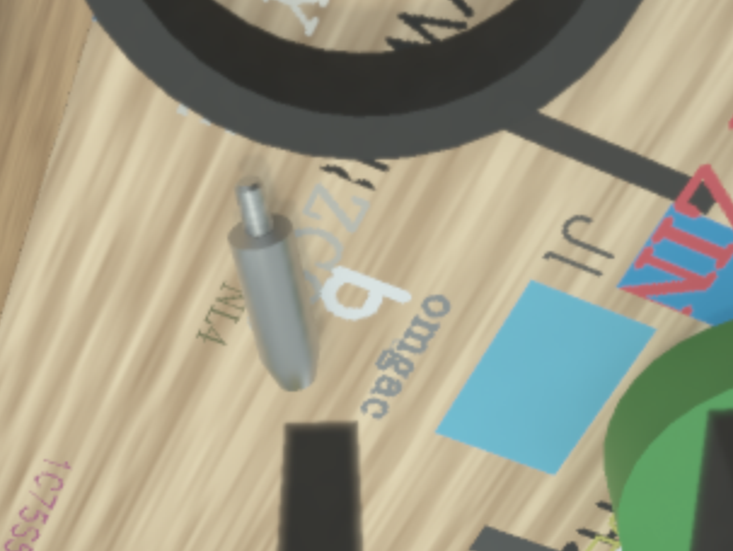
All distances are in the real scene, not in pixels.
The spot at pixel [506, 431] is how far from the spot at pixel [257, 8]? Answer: It's about 4.2 inches.
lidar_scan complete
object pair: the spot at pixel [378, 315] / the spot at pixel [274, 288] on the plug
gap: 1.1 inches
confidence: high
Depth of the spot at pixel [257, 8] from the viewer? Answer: The depth is 9.4 inches.
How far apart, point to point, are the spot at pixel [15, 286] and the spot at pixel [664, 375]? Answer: I get 5.2 inches.
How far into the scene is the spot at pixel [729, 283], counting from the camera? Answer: That's 10.7 inches.
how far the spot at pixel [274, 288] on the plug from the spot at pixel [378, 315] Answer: No need to estimate: it's 1.1 inches.
